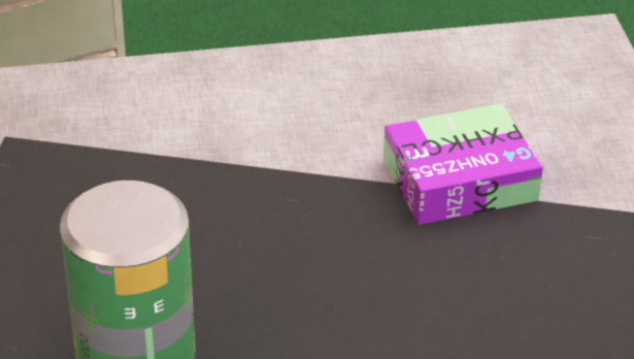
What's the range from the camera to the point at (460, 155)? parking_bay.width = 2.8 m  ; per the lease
1.023 m
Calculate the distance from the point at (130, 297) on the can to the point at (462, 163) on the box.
0.275 m
